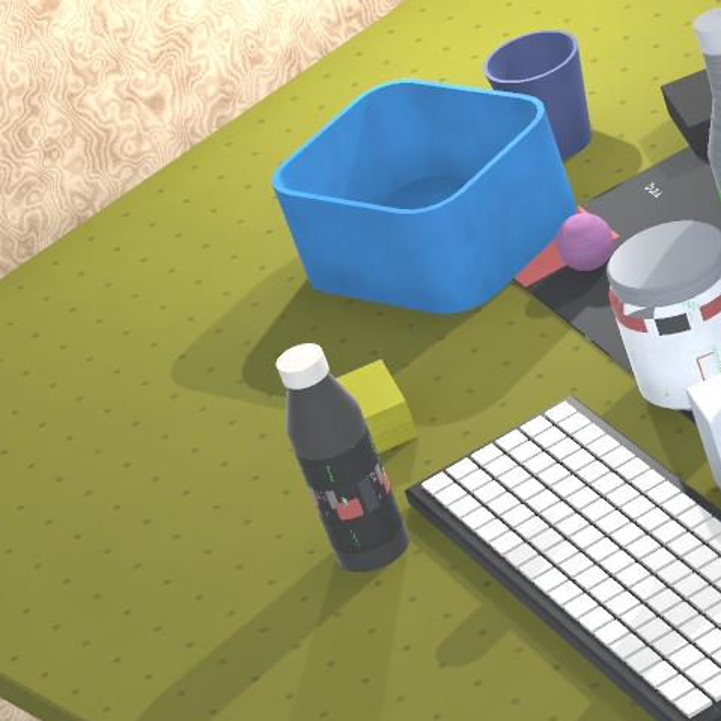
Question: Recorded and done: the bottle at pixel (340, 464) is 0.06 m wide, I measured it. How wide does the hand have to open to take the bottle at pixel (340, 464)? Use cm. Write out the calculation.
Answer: Real span ≈ 6.0 cm (from the question)
No estimate is needed, so the answer is 6.0 cm.
